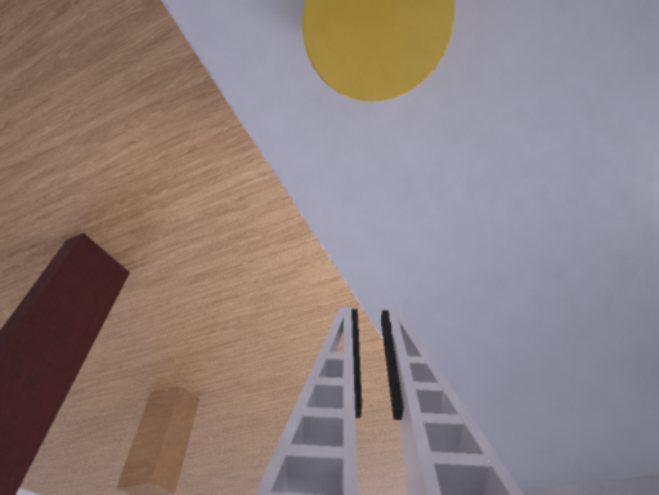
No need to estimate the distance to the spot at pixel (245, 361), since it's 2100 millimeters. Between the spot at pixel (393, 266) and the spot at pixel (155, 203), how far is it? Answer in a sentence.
It comes to 1331 millimeters.

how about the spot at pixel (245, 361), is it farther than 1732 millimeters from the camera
Yes.

